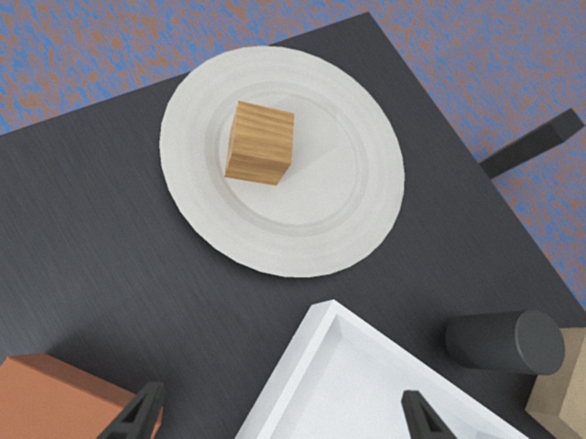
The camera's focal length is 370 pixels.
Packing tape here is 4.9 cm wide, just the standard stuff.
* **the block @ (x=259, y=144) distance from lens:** 28.2 cm.
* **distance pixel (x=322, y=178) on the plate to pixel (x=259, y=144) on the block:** 8.3 cm.
